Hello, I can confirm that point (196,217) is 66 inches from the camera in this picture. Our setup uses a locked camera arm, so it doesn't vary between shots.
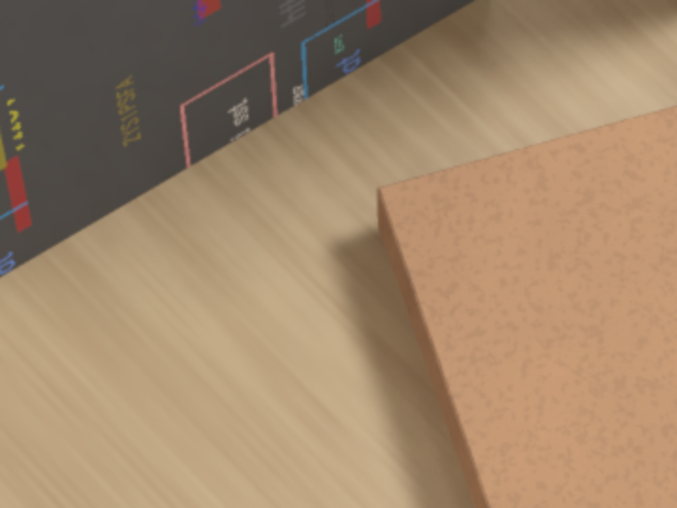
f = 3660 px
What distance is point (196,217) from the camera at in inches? 66 inches, going by the figure you gave.
